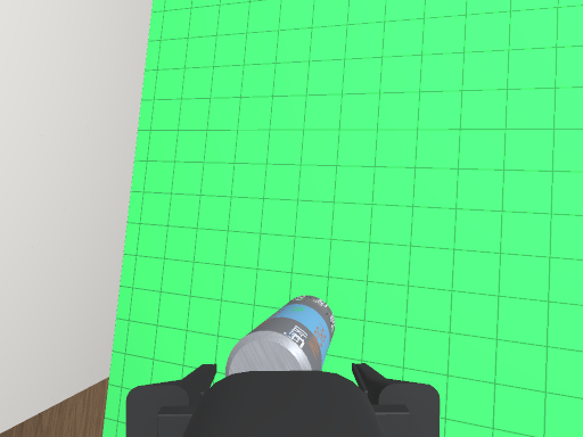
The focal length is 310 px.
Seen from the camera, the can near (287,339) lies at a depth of 17.4 cm.
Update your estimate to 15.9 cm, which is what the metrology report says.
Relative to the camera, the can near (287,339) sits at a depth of 15.9 cm.
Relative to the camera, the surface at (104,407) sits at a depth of 113.5 cm.
